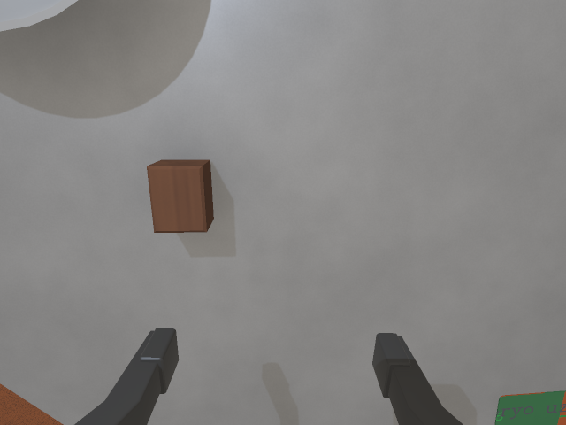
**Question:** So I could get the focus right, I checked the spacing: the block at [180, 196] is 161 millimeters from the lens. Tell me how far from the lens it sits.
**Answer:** 161 millimeters, as you mentioned.

